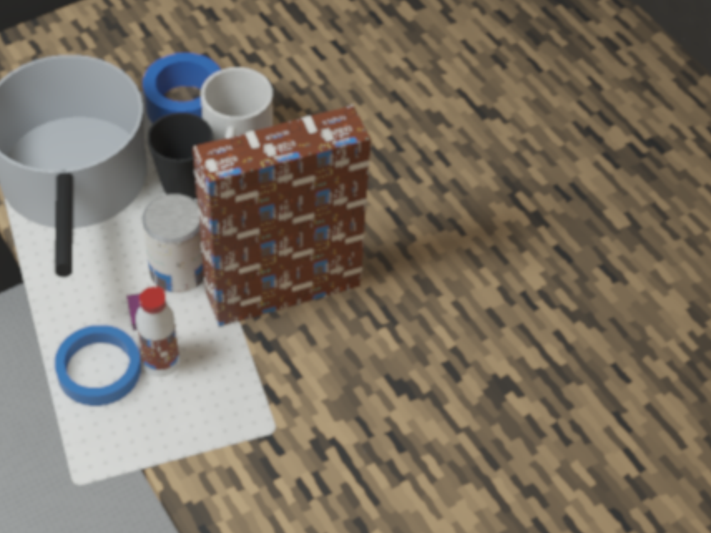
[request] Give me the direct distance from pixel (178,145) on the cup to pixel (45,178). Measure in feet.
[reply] That's roughly 0.6 feet.
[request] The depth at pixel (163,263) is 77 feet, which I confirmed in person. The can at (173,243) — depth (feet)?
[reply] Maybe 5.2 feet.
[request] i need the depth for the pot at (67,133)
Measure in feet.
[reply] About 6 feet.
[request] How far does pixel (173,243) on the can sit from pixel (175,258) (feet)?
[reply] I'd say 0.1 feet.
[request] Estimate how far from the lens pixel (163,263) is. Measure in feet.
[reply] It looks closer to 5.3 feet, so I'd double-check that 77 feet.
